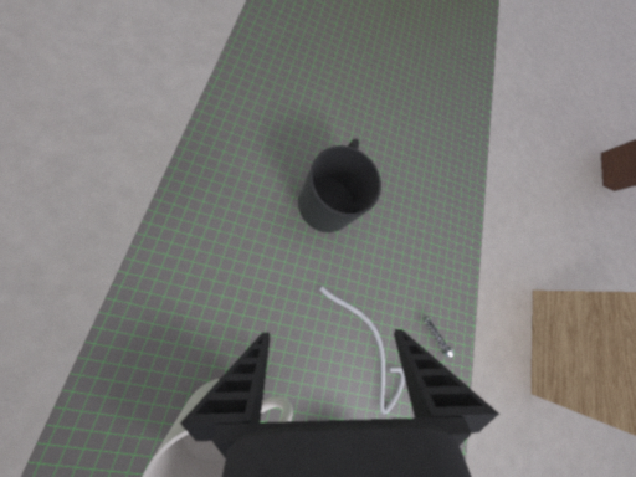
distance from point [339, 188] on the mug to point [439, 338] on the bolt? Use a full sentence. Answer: The 3D distance between point [339, 188] on the mug and point [439, 338] on the bolt comes to 10.6 inches.
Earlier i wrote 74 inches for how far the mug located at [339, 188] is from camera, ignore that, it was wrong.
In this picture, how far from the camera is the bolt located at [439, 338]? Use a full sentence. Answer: Seen from the camera, the bolt located at [439, 338] lies at a depth of 13.6 inches.
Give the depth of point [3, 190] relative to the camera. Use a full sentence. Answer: Point [3, 190] is at a depth of 35.3 inches.
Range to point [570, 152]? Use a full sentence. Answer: The depth of point [570, 152] is 69.9 inches.
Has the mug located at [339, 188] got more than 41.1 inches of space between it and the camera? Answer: Nope
